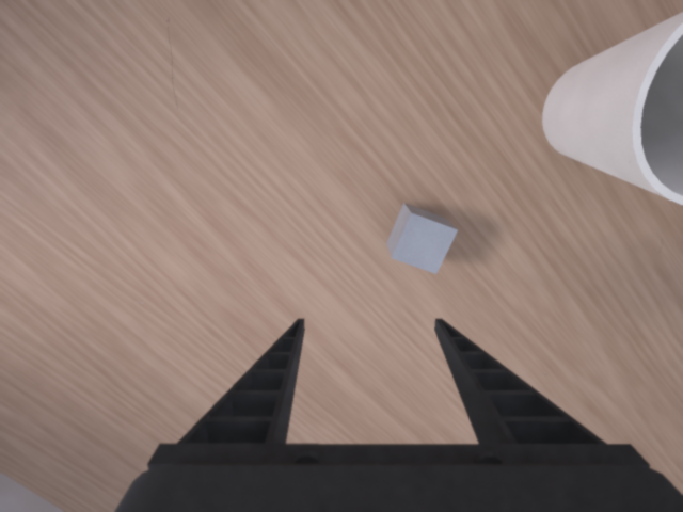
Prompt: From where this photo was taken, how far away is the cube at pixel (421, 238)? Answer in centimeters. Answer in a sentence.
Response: Along the camera's viewing axis, the cube at pixel (421, 238) is 22.1 centimetres out.

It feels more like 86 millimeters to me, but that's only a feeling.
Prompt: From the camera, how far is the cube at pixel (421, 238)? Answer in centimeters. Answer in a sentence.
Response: The camera sees the cube at pixel (421, 238) at a depth of 22.1 centimetres.

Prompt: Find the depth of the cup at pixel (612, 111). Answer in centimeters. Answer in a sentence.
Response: Measured from the camera, the cup at pixel (612, 111) is 15.3 centimetres away.

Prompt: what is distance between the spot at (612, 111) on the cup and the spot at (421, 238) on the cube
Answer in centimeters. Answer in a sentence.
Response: Between the spot at (612, 111) on the cup and the spot at (421, 238) on the cube, the distance is 10.6 centimetres.

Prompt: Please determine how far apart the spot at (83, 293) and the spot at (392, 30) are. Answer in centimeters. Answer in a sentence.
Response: The direct distance between the spot at (83, 293) and the spot at (392, 30) works out to 27.3 centimetres.

